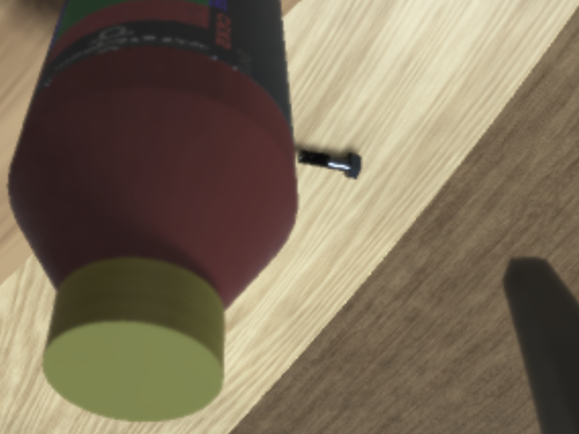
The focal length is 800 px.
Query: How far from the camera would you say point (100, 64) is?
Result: 14.3 centimeters
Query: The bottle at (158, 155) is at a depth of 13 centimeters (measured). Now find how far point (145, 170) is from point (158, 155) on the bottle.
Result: 0.3 centimeters
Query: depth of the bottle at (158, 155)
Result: 13 centimeters
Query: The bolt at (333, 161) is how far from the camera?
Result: 25.9 centimeters
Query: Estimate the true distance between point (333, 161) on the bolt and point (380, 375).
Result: 169.9 centimeters
